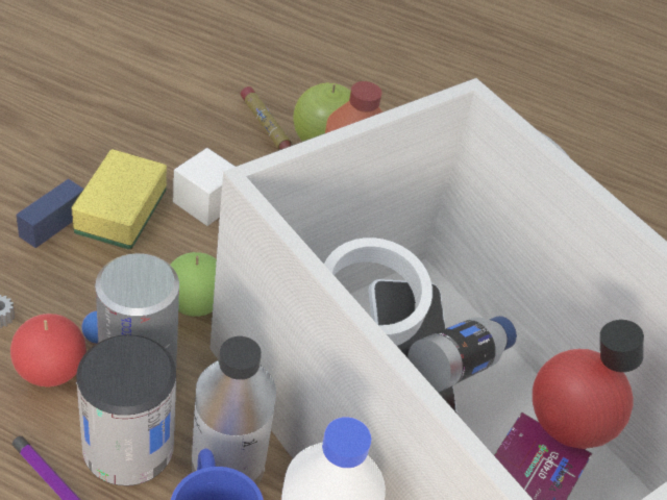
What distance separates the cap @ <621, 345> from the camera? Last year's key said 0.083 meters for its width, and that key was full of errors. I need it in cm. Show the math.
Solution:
Real size ≈ 3.1 cm
Edge pixels: (600, 346), (643, 346)
Size in pixels = 643 - 600 = 43 px
Focal length ≈ 1010 px
Distance from the camera = focal length * real size / size in pixels = 1010 * 3.1 / 43 = 72.8 cm
